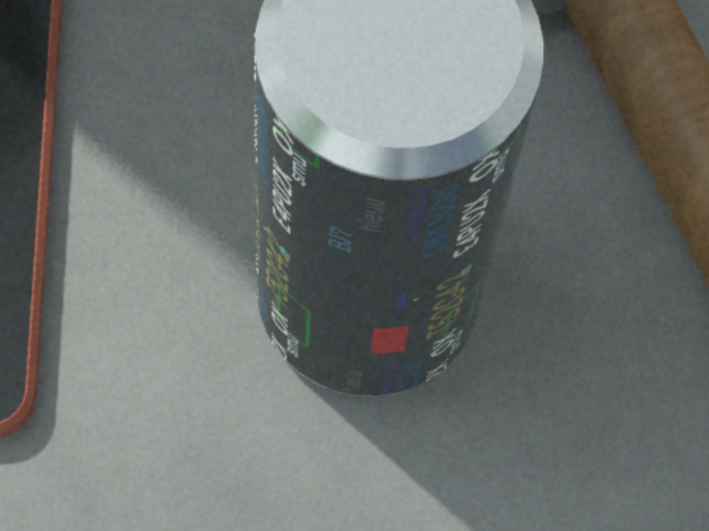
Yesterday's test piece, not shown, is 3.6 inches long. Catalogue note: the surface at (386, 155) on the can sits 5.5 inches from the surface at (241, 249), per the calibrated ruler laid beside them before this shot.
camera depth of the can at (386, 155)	14.8 inches
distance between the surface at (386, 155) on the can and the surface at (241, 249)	5.5 inches
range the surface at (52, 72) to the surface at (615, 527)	6.9 inches
